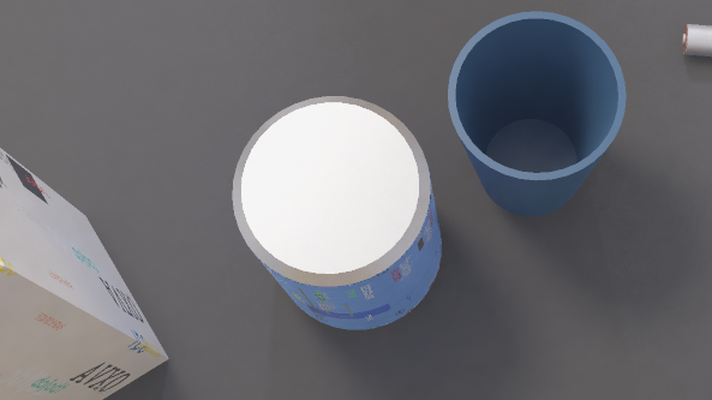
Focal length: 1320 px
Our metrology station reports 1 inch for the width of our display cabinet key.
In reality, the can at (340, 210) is 2.8 inches wide.
